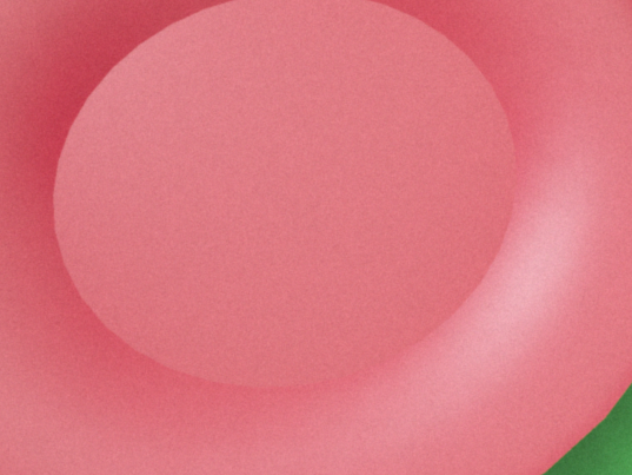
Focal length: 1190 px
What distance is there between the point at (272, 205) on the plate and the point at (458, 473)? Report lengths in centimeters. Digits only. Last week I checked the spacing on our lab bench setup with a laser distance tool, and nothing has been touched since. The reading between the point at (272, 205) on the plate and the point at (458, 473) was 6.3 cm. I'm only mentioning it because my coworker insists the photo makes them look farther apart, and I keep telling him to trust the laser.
6.3
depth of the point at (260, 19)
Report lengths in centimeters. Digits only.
24
